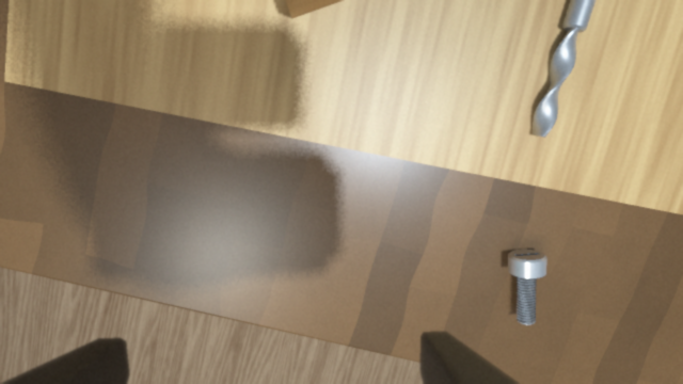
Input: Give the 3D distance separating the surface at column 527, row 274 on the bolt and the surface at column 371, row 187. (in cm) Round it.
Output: about 9 cm
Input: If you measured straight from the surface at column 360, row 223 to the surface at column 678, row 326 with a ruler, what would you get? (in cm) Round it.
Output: about 20 cm
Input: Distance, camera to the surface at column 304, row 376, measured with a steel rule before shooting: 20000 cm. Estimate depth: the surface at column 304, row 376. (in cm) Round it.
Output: It looks closer to 109 cm, so I'd double-check that 20000 cm.
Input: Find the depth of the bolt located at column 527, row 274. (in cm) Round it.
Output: about 23 cm
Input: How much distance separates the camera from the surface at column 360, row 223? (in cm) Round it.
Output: about 24 cm
